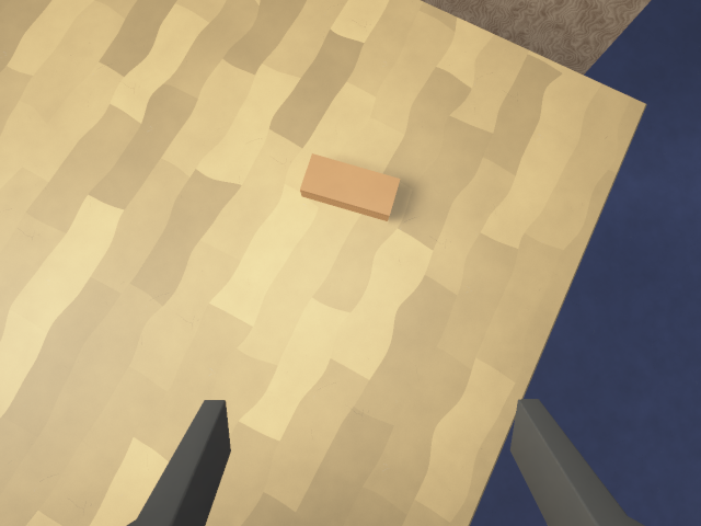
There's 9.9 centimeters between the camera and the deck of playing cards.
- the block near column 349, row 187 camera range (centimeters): 37.8
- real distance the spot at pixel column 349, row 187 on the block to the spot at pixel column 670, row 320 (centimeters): 129.1
